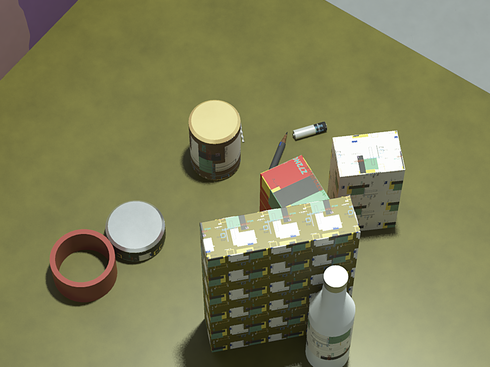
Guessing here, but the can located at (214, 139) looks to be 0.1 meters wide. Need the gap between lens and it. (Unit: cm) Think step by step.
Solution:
Actual size: about 7.2 cm
Edge pixels: (189, 140), (240, 140)
Size in pixels = 240 - 189 = 51 px
Focal length: about 1510 px
Distance from the camera = focal length * actual size / size in pixels = 1510 * 7.2 / 51 = 213.2 cm
